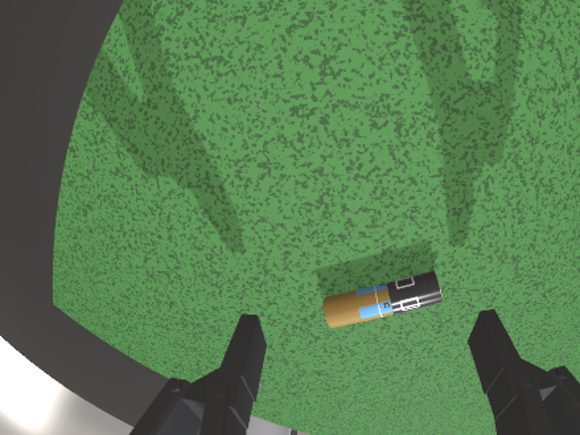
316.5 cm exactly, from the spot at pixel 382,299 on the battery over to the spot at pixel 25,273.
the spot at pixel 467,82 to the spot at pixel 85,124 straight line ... 17.5 cm
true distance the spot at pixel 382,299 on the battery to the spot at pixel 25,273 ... 316.5 cm
